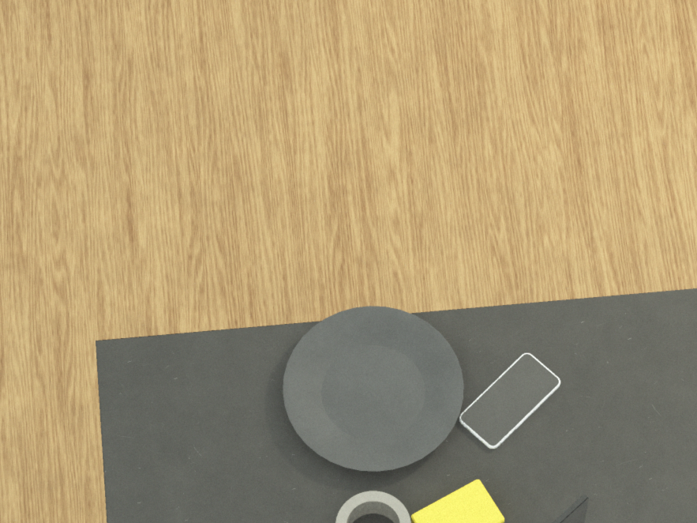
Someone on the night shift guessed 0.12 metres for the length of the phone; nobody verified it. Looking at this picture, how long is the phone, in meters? Roughly 0.15 metres.
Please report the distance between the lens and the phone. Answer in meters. 4.36 metres or so.
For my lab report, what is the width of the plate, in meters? Roughly 0.26 metres.
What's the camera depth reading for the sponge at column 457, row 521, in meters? Maybe 4.26 metres.
